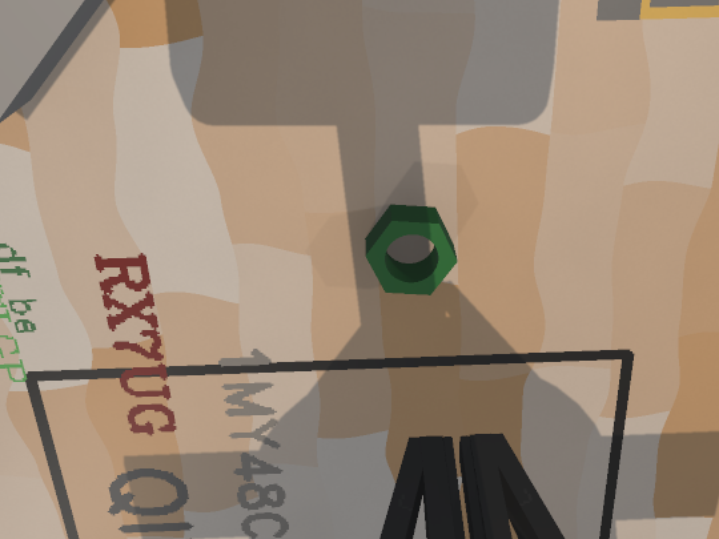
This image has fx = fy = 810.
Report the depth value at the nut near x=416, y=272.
200 mm

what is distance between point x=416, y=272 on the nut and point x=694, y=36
84 mm

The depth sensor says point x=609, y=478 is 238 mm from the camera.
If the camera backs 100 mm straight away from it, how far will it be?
338 mm

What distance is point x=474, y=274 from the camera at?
206 mm

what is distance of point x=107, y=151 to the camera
192 mm

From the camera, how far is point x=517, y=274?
206 mm

